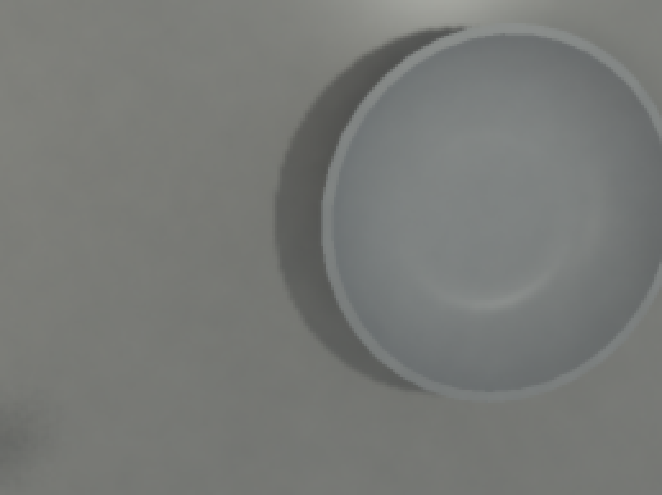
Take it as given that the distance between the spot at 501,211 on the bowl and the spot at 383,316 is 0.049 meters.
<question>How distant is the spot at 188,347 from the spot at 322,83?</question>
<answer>The vector from the spot at 322,83 to the spot at 188,347 has a length of 0.084 meters.</answer>
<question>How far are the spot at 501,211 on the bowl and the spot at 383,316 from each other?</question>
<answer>The segment joining the spot at 501,211 on the bowl and the spot at 383,316 has a length of 0.049 meters.</answer>
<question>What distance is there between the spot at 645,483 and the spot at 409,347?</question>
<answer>Taking depth into account, the spot at 645,483 and the spot at 409,347 are 0.106 meters apart.</answer>
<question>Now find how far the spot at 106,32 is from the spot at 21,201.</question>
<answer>In the real scene, the spot at 21,201 and the spot at 106,32 are separated by 0.051 meters, point to point.</answer>
